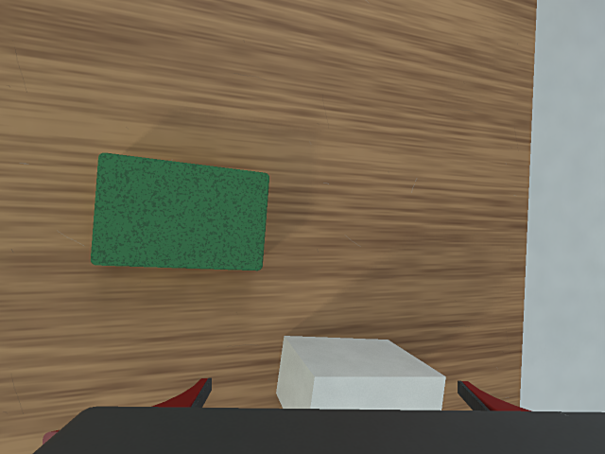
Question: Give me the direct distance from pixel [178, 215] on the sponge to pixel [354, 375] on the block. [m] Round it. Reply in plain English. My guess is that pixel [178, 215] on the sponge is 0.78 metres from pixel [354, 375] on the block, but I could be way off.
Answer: 0.15 metres

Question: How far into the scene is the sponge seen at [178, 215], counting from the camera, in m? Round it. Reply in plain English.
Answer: Roughly 0.21 metres from the viewpoint.

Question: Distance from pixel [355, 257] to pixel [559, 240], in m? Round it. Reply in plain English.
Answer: Somewhere around 1.37 metres.

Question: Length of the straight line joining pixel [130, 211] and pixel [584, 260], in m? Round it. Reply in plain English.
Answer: Approximately 1.67 metres.

